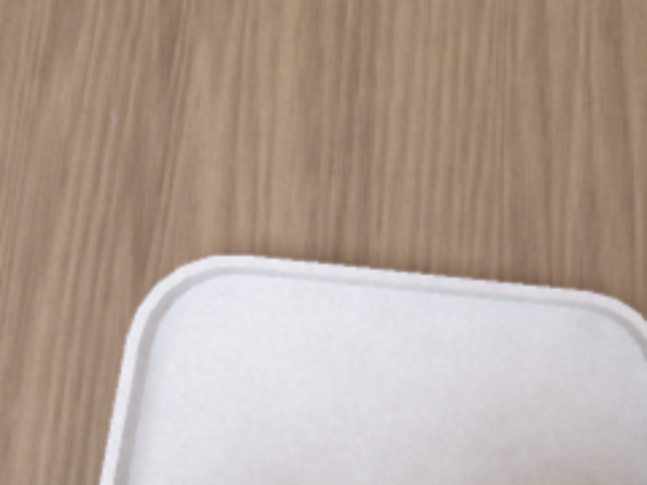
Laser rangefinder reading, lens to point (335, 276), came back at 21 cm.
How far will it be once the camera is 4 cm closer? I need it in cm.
17 cm
